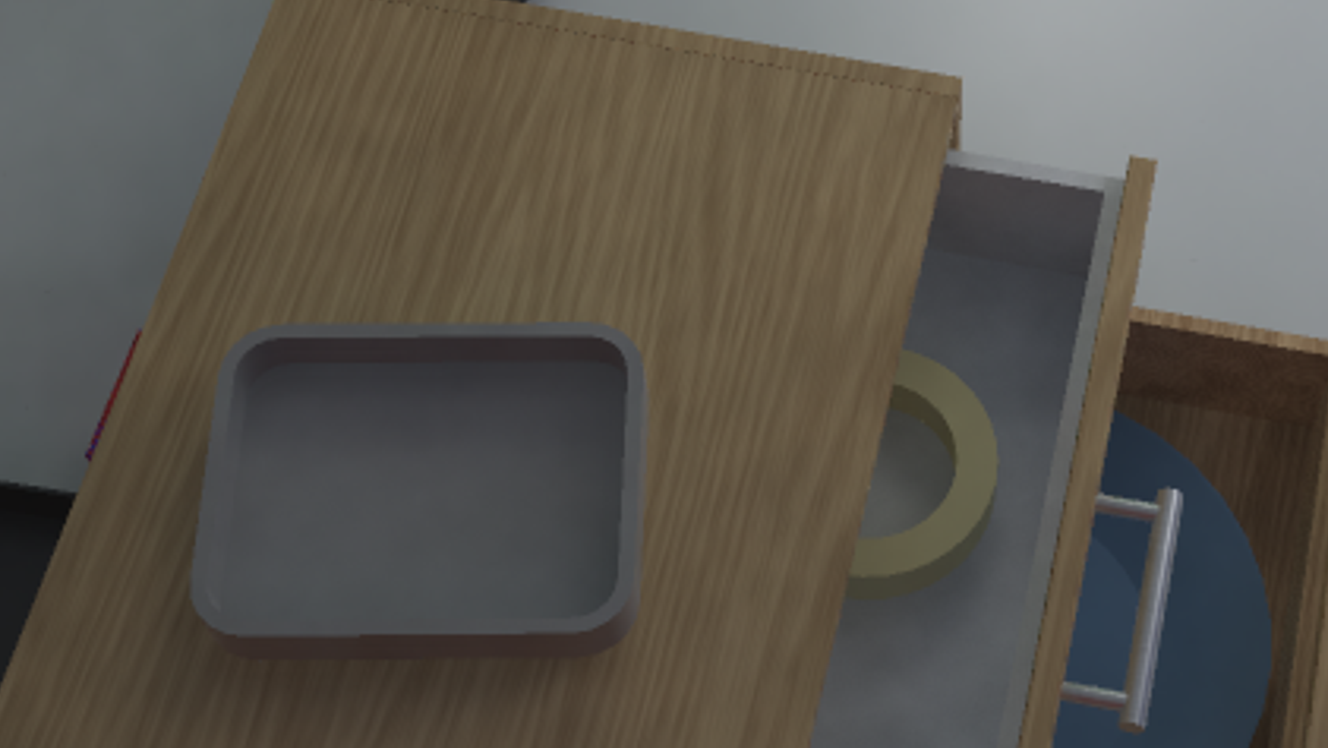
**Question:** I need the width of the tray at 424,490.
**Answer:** Approximately 16.6 cm

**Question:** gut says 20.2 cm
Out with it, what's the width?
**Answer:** Approximately 16.6 cm

